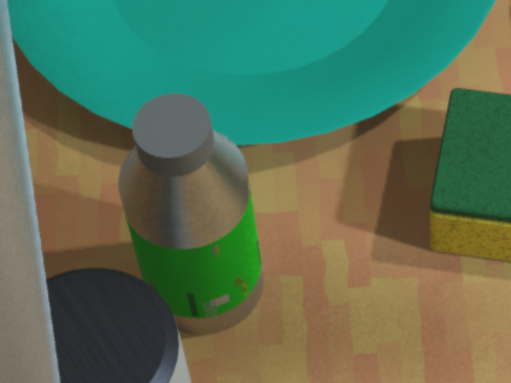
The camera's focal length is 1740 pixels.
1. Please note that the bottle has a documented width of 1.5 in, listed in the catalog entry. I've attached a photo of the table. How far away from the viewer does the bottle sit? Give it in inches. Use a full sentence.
Measured from the camera, the bottle is 20.4 in away.
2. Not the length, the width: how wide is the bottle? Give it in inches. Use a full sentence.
Width-wise, the bottle comes in at 1.5 in.
